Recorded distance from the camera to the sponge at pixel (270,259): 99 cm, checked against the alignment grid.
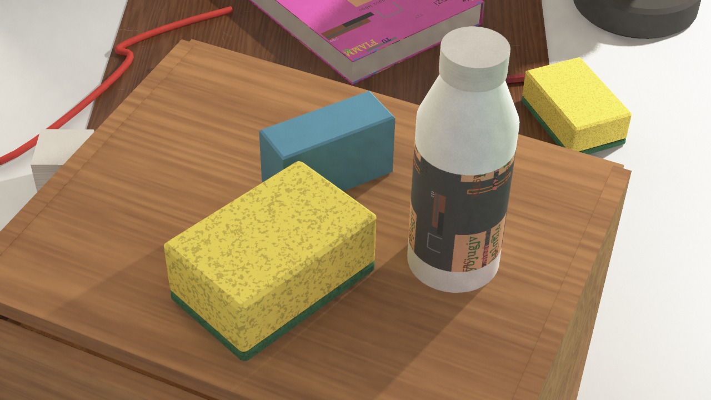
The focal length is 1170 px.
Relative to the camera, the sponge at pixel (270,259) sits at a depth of 99 cm.
